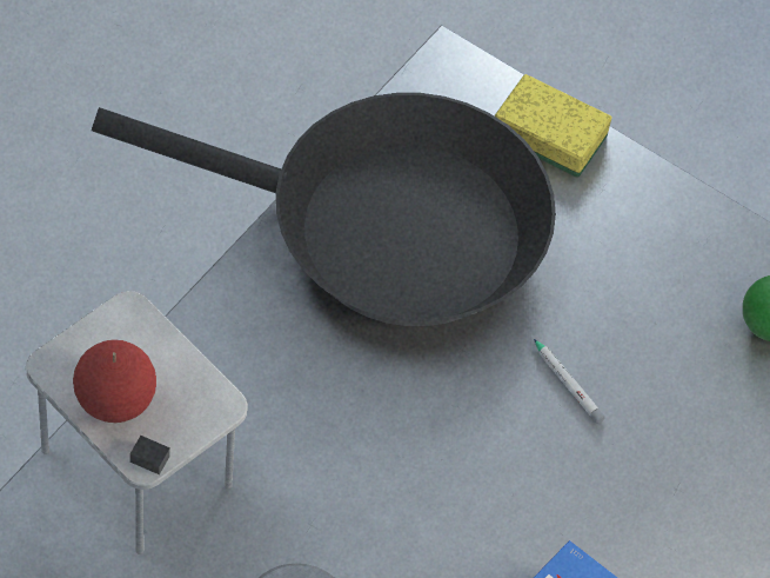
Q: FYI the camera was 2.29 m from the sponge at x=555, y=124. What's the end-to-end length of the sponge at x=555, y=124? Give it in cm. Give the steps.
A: Distance = 229.0 cm (given)
Endpoints: (504, 101), (598, 148)
Apparent span = sqrt((598 - 504)^2 + (148 - 101)^2) = 105 px
Focal length ≈ 2600 px
Physical span = distance * apparent span / focal length = 229.0 * 105 / 2600 = 9.2 cm
